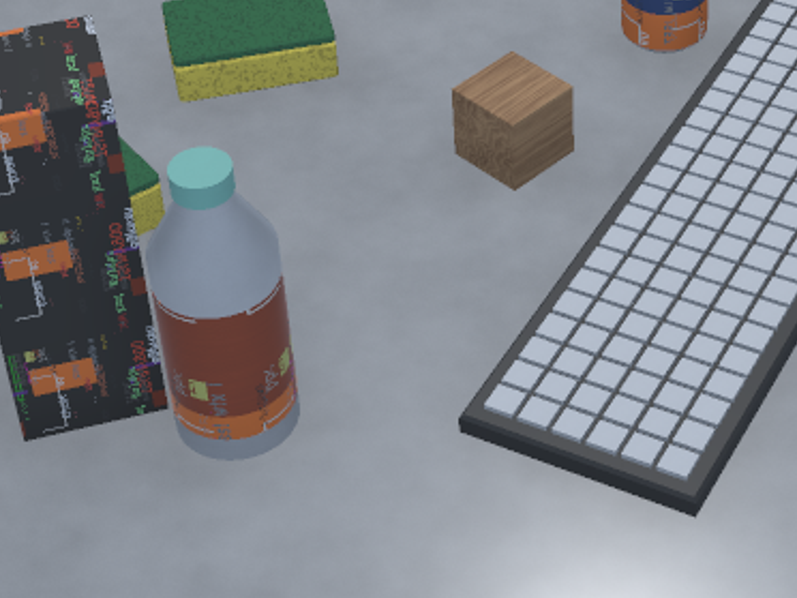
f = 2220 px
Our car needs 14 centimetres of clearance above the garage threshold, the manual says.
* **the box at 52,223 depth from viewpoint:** 104 centimetres.
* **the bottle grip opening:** 6 centimetres.
